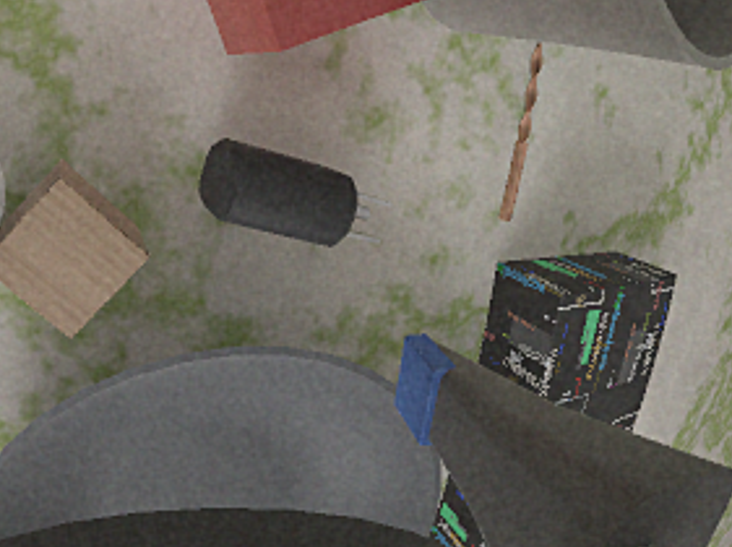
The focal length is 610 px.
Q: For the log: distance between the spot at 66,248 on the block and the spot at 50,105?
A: 51 millimetres
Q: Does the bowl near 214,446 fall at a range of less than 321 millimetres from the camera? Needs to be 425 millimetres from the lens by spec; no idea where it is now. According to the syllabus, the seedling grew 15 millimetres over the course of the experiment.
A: yes
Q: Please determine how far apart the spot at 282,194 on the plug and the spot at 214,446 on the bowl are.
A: 112 millimetres
